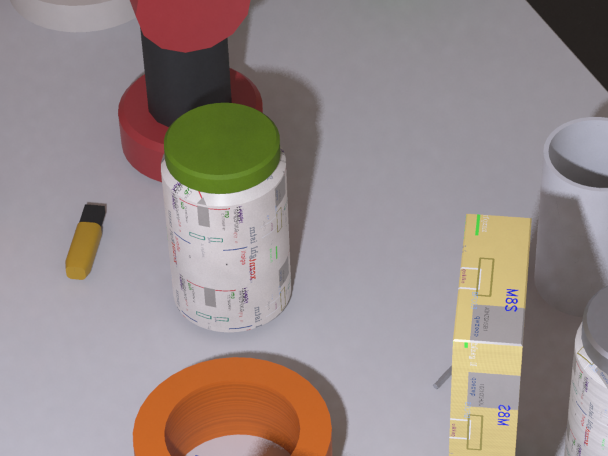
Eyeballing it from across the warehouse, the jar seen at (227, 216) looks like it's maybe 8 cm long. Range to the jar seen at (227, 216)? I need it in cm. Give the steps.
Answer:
Physical size ≈ 14.3 cm
Endpoints: (220, 103), (231, 331)
Size in pixels = √((231 − 220)² + (331 − 103)²) = 228 px
Focal length ≈ 2070 px
Distance = focal length × physical size ÷ size in pixels = 2070 × 14.3 ÷ 228 = 129.8 cm
